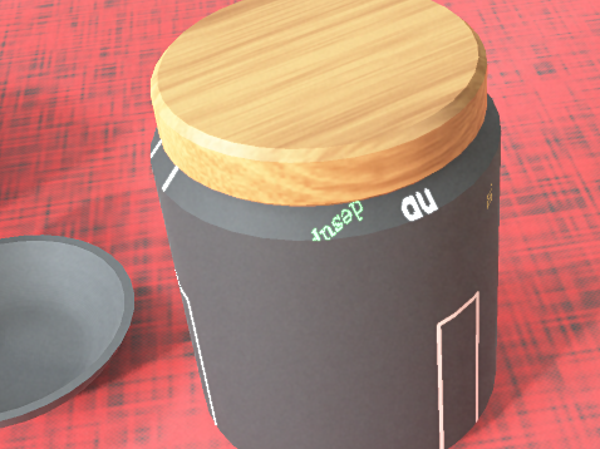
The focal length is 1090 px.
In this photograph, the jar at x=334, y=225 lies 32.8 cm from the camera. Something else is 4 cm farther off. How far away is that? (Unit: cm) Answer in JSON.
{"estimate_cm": 36.8}

